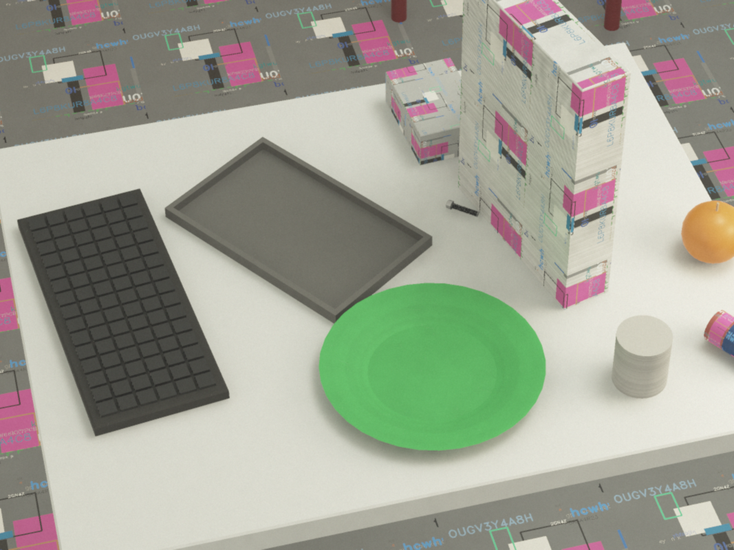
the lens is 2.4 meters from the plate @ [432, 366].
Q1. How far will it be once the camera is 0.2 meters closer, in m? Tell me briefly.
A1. That comes to 2.2 meters.

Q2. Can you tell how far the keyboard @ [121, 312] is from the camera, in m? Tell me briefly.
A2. The depth is 2.45 meters.

